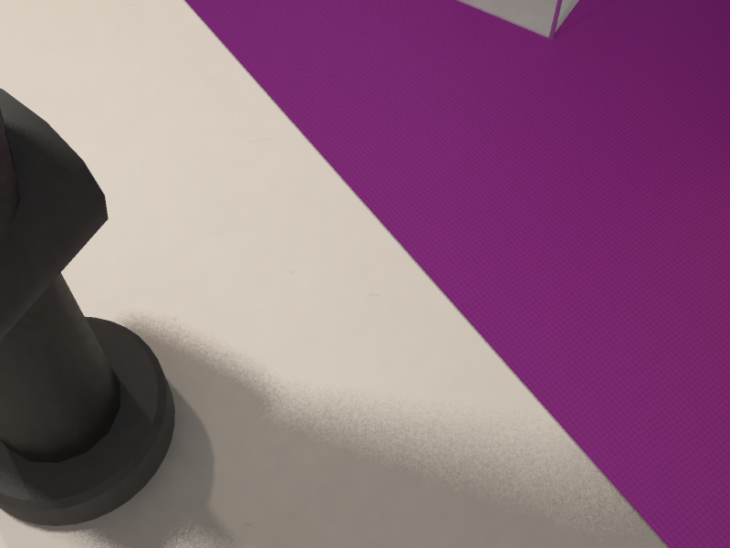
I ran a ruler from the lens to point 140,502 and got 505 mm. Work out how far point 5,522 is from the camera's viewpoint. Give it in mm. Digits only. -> 499
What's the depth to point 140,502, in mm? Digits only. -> 505
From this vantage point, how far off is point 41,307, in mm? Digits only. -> 385
